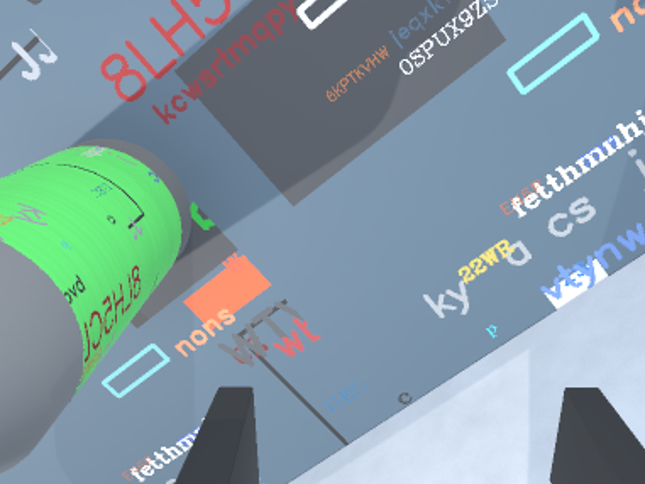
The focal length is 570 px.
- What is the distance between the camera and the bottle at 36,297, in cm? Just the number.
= 14
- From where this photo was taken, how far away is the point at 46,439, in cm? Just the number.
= 30
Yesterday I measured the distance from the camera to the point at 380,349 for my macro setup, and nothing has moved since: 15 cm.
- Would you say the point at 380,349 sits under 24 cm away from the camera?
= yep
